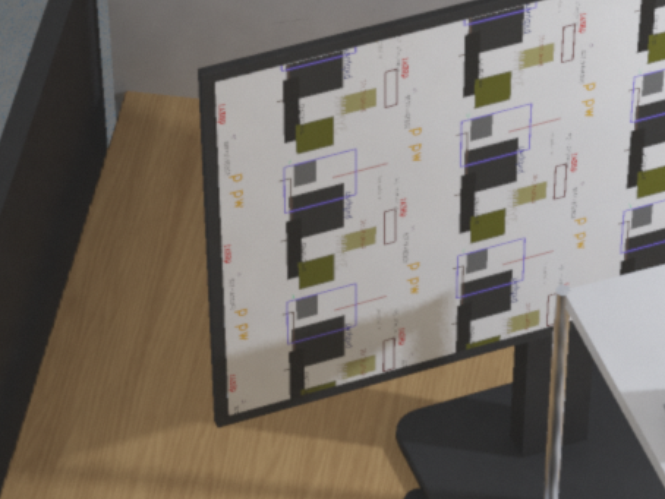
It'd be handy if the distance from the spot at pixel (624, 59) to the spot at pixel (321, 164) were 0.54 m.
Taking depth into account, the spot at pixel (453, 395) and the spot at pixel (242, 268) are 0.38 m apart.
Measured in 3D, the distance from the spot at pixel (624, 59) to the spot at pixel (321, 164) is 0.23 m.
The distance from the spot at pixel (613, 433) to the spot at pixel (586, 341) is 0.37 m.
